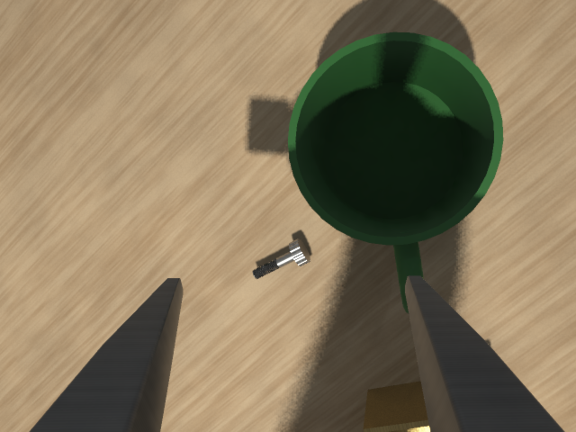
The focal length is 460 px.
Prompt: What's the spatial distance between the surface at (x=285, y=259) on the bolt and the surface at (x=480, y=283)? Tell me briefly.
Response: Approximately 10.3 centimeters.

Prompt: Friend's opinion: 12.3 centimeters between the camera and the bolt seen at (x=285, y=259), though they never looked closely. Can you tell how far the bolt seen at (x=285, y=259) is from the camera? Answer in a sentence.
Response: The depth is 25 centimeters.

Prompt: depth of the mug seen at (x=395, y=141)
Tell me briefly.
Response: Looks like 23.7 centimeters.

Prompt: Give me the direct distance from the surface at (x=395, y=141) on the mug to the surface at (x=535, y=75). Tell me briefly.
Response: Around 7.4 centimeters.

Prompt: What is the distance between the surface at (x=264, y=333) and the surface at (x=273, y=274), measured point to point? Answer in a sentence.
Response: My estimate is 3.5 centimeters.

